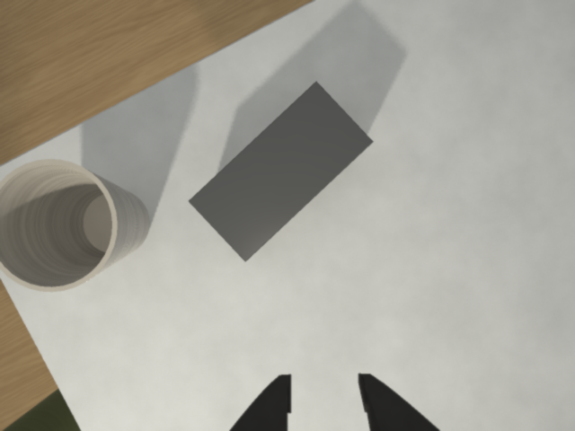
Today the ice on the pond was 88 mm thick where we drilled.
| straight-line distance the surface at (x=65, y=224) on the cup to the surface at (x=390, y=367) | 284 mm |
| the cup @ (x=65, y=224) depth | 295 mm |
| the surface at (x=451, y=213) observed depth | 321 mm |
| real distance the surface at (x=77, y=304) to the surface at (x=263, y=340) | 157 mm |
